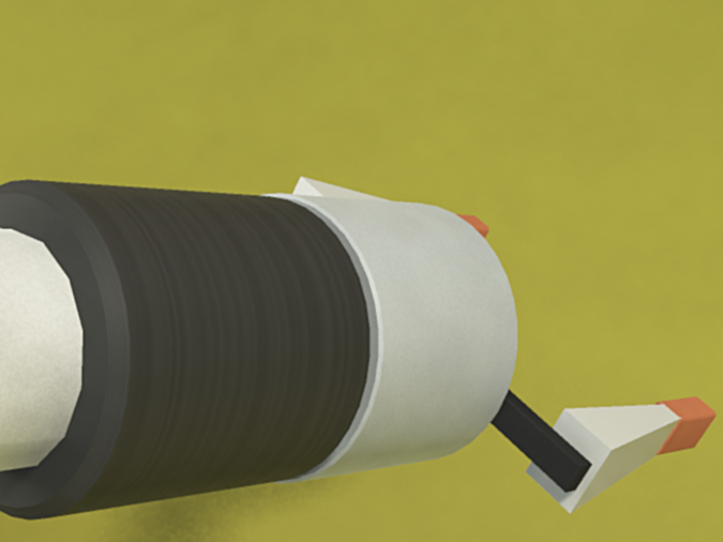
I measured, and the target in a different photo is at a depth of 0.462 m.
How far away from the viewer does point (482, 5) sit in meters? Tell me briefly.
Close to 0.89 m.
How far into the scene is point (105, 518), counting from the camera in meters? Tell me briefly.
0.659 m or so.
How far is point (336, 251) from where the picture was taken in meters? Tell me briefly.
Looks like 0.319 m.
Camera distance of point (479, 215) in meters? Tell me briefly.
Roughly 0.782 m from the viewpoint.
